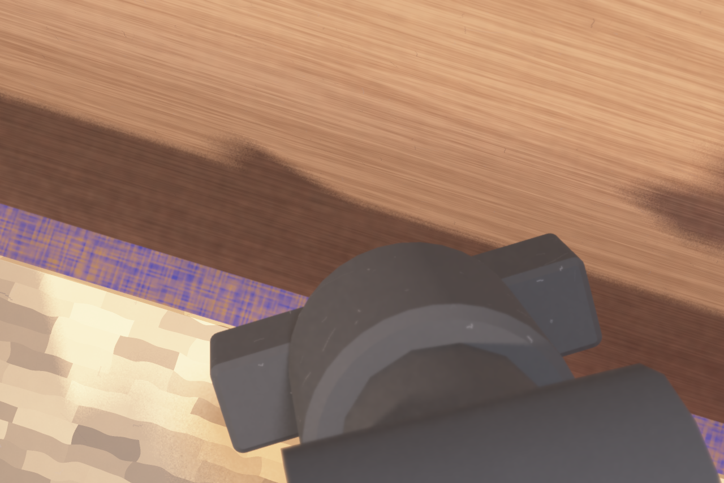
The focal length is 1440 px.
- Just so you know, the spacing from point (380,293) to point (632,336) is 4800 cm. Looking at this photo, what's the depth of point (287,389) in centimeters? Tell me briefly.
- Close to 41.8 cm.
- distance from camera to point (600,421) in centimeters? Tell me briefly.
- Approximately 26.7 cm.
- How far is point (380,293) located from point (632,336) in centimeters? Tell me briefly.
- It looks closer to 76.8 cm, so I'd double-check that 4800 cm.
